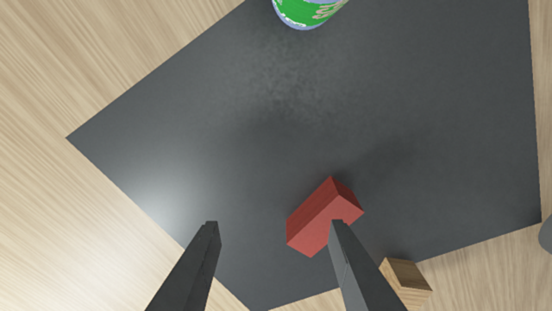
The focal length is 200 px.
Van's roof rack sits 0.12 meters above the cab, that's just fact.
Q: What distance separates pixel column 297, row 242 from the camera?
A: 0.176 meters
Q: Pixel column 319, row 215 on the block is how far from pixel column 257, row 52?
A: 0.131 meters
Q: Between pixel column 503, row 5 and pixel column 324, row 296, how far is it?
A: 0.311 meters
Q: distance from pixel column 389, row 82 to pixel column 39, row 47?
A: 0.251 meters
